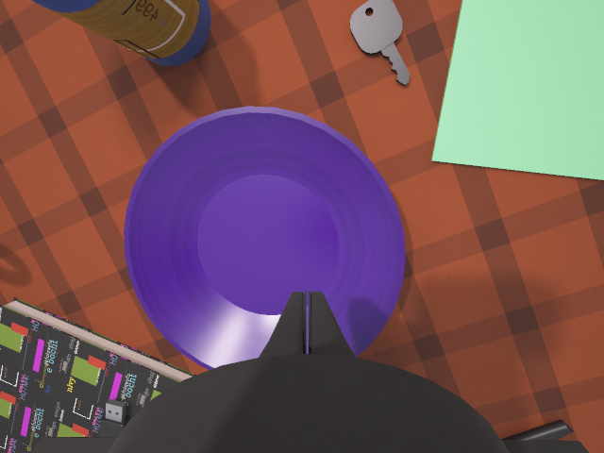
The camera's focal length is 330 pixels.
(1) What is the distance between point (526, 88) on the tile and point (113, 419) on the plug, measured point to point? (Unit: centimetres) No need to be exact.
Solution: 32 centimetres.
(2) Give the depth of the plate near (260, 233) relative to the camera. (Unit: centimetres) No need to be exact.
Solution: 20 centimetres.
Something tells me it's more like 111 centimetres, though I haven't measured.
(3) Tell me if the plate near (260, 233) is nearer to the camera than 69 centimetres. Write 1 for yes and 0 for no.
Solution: 1
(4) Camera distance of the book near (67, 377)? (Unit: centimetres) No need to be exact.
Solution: 23 centimetres.
